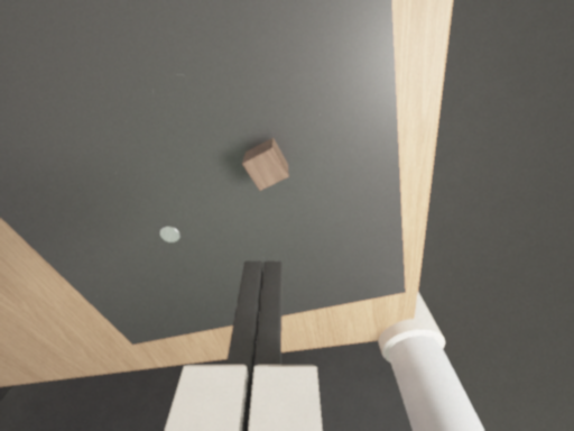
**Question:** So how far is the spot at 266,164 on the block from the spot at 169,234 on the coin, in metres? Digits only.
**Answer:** 0.145

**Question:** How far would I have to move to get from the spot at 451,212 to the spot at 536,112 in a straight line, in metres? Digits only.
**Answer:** 0.543

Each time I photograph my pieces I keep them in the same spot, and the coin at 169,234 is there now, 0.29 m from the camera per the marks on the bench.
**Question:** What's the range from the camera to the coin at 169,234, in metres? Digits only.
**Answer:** 0.29

